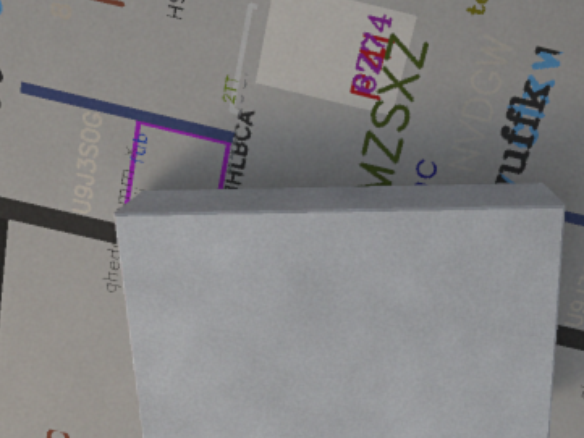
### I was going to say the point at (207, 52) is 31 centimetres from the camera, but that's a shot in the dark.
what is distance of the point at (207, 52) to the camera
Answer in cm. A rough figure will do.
25 centimetres

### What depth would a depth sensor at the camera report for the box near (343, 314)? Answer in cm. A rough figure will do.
23 centimetres

